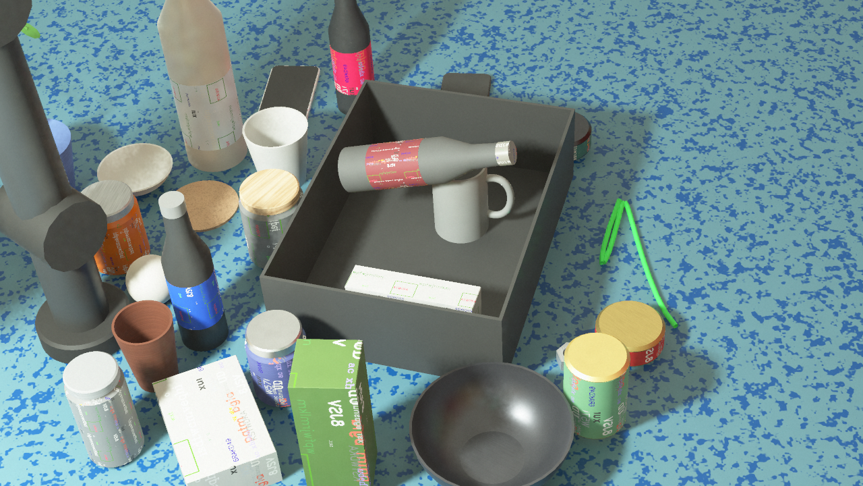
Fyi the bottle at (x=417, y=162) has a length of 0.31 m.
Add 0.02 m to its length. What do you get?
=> 0.33 m.
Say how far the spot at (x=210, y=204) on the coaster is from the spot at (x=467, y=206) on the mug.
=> 0.5 m.
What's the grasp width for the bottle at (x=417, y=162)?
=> 0.08 m.
